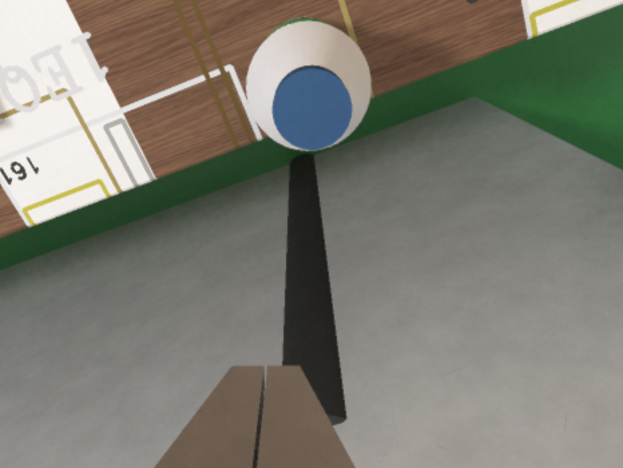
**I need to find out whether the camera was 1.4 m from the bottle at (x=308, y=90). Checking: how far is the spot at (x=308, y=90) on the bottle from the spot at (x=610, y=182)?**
0.611 m

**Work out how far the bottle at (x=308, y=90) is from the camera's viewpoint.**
0.191 m

